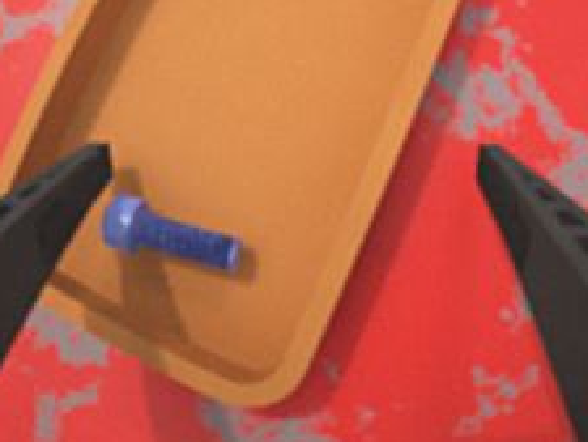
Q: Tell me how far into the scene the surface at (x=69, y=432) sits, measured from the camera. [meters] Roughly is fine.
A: Approximately 0.14 metres.
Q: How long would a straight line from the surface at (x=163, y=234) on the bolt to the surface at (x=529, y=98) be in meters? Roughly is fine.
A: Approximately 0.09 metres.
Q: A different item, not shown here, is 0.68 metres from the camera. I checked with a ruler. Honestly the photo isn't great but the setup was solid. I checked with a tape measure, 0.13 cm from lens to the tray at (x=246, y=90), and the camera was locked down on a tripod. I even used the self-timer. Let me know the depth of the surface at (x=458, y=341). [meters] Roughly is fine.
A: Approximately 0.13 metres.
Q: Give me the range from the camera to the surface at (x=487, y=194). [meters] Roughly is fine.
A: Approximately 0.11 metres.
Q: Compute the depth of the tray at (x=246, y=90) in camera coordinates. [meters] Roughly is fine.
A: I think there's been a mix-up: it looks like 0.13 metres, not 0.13 cm.
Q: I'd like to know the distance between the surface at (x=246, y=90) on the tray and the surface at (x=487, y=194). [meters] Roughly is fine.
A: Approximately 0.06 metres.
